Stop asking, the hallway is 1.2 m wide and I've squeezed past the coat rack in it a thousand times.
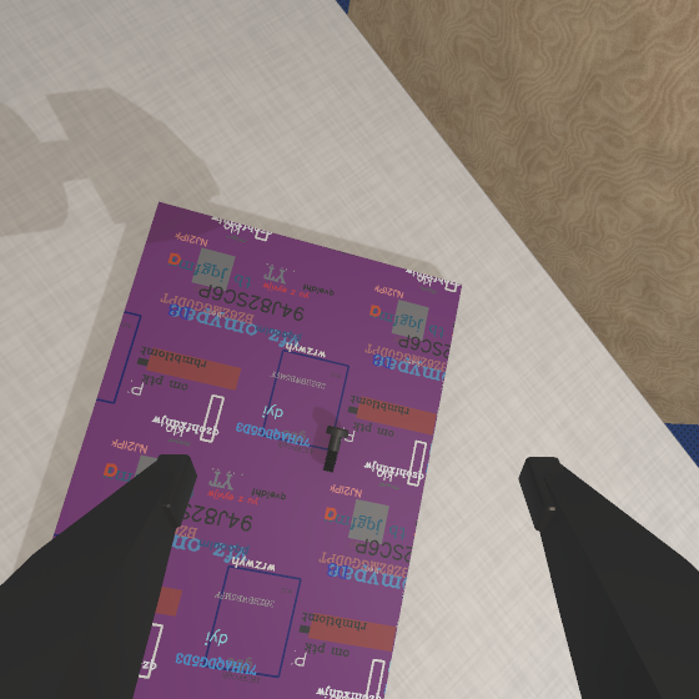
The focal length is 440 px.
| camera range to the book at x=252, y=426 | 0.22 m |
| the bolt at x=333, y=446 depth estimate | 0.22 m |
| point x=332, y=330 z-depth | 0.23 m |
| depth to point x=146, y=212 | 0.24 m |
